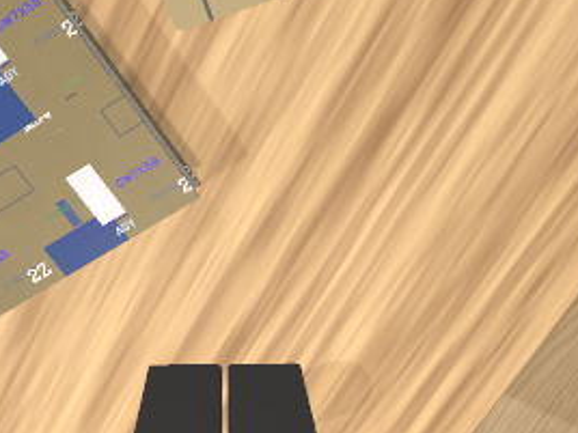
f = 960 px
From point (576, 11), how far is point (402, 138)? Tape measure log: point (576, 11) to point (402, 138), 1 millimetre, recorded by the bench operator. Roughly 76 millimetres. The 1 millimetre figure must have the wrong number or unit.
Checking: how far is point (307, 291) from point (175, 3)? 128 millimetres
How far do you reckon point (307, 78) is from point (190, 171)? 57 millimetres
